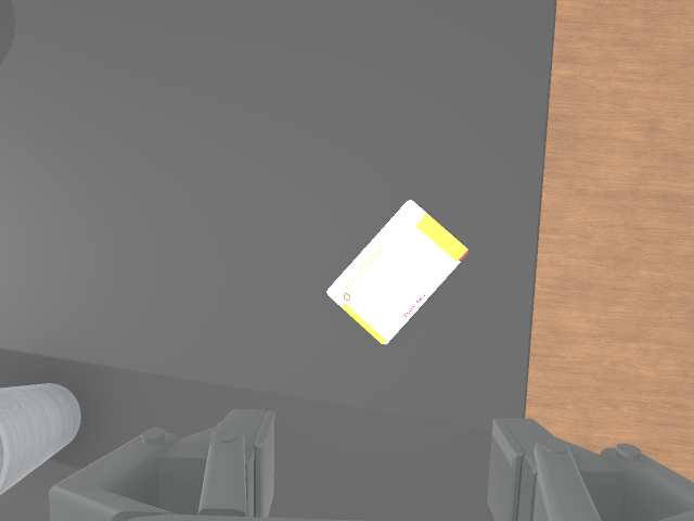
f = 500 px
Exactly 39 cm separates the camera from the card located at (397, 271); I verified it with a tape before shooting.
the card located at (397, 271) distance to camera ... 39 cm.
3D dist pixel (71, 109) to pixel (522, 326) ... 40.4 cm.
